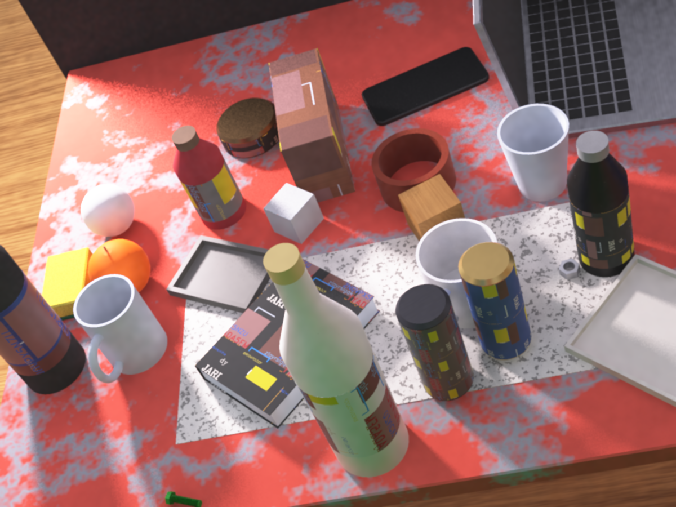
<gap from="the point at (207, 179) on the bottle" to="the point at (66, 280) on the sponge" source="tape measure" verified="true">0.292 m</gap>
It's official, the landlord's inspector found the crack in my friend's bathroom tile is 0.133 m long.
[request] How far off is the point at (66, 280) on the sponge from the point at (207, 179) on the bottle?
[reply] 0.292 m
